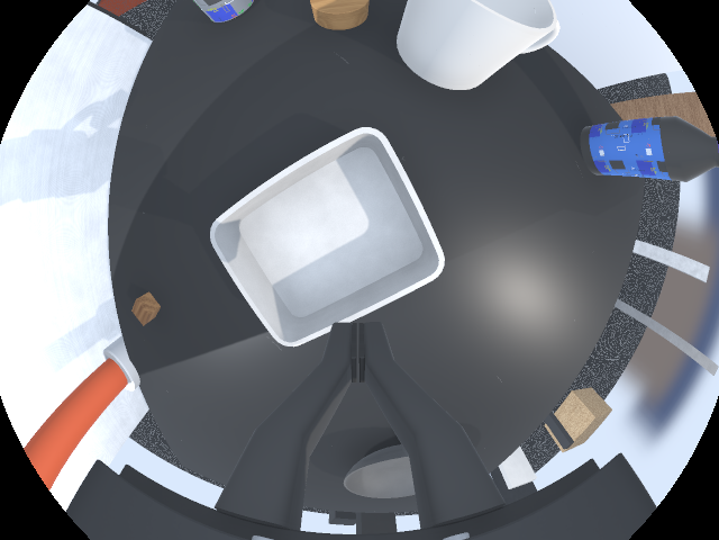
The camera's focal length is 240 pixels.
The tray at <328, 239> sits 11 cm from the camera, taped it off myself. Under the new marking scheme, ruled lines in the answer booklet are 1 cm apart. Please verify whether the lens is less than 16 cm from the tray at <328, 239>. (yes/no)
yes

